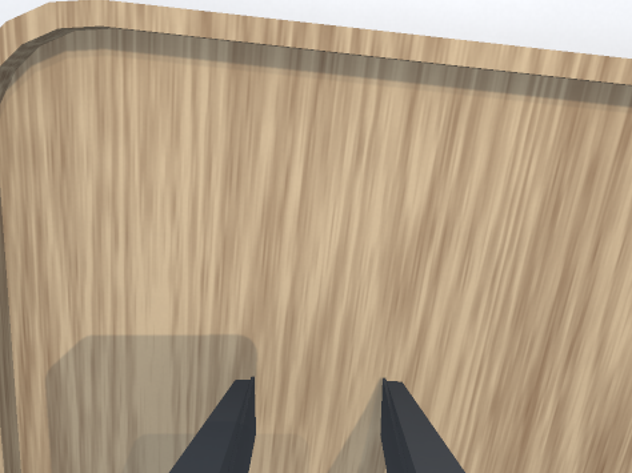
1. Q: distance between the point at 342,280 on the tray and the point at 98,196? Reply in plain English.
0.056 m or so.
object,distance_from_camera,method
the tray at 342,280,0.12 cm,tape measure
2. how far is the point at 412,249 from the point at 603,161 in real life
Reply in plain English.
They're about 0.043 m apart.
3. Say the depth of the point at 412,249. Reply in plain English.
Close to 0.122 m.
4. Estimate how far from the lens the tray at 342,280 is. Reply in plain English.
Roughly 0.124 m. The 0.12 cm figure must have the wrong number or unit.
